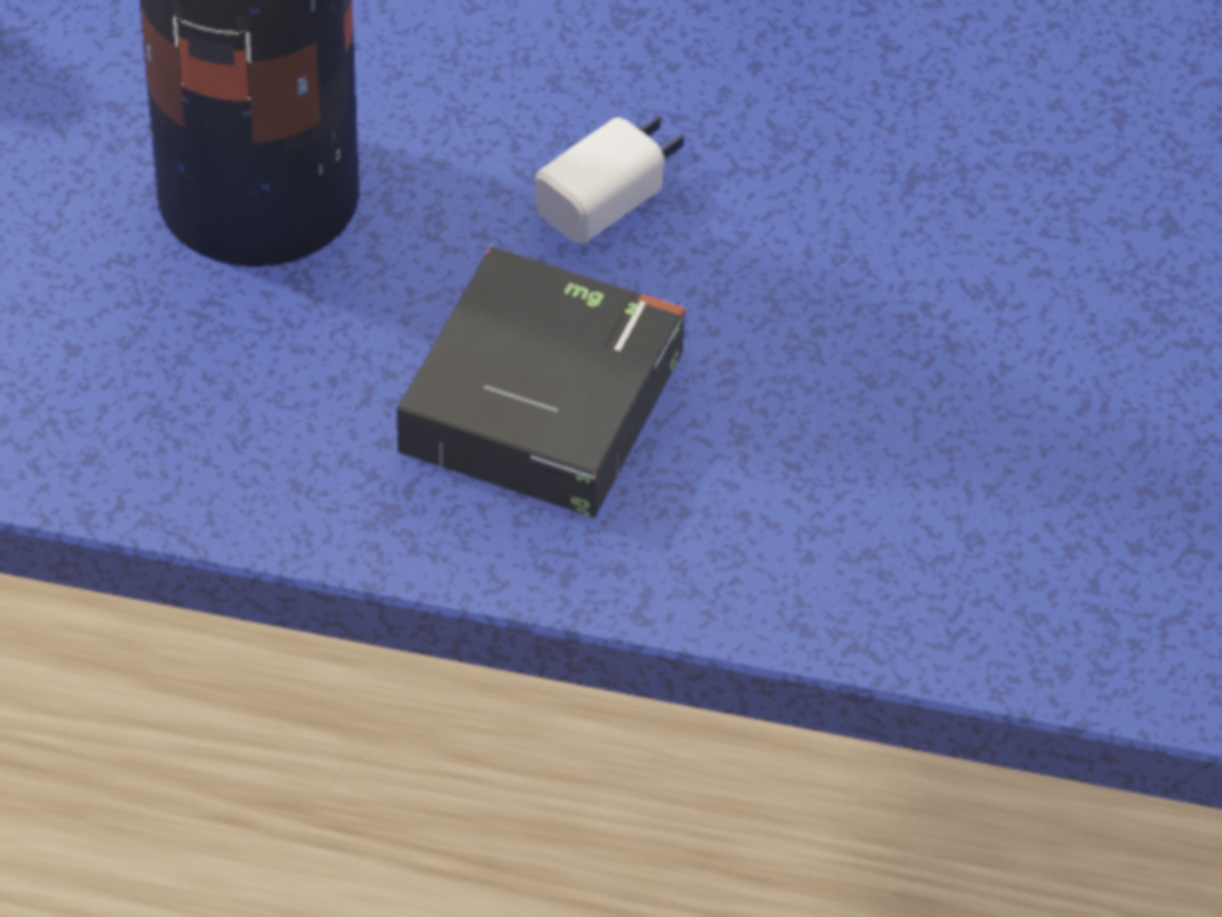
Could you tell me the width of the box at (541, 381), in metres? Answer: 0.08 m.
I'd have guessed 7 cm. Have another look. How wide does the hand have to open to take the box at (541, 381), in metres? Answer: 0.08 m.
